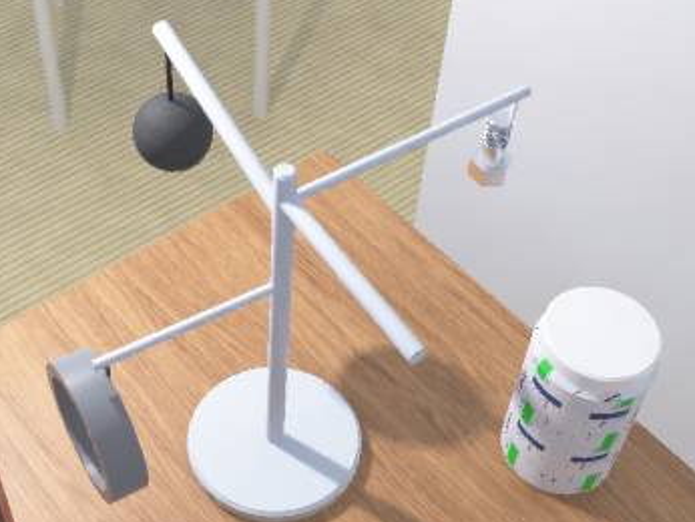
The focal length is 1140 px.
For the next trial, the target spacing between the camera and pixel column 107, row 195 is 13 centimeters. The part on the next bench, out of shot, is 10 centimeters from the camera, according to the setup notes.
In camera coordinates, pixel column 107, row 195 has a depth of 203 centimeters.
